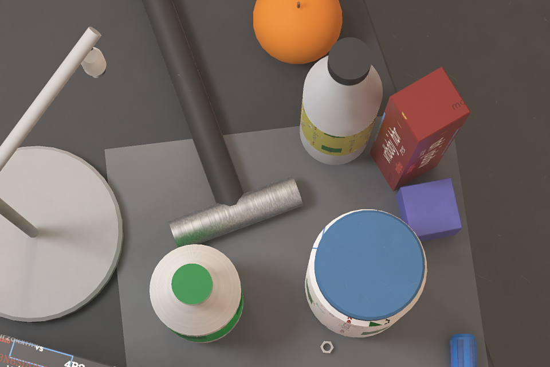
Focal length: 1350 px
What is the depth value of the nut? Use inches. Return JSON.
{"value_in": 43.9}
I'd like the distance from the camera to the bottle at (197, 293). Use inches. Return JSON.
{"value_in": 38.8}
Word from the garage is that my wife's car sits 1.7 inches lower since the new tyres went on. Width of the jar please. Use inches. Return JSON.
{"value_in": 3.4}
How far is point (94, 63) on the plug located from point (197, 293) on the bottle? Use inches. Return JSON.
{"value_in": 7.6}
